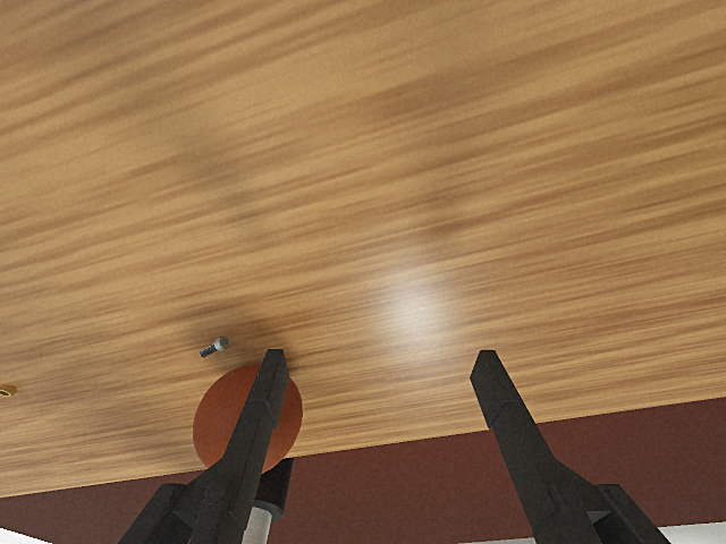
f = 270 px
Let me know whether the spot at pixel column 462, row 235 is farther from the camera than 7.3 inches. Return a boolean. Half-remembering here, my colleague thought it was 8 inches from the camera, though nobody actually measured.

False.

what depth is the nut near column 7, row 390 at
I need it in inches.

8.8 inches.

